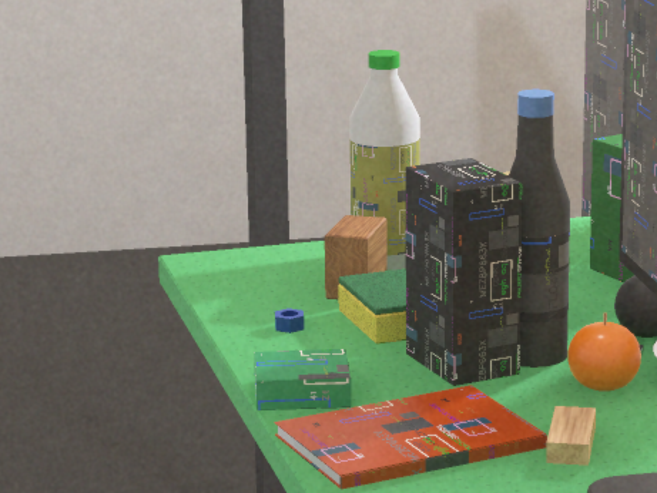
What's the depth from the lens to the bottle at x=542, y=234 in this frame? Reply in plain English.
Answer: 6 feet from the camera.
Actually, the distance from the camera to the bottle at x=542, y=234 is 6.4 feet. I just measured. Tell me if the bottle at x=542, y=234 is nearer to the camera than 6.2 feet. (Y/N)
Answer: N
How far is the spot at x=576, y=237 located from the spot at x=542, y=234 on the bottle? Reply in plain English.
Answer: I get 1.4 feet.
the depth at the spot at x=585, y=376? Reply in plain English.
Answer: 6.3 feet.
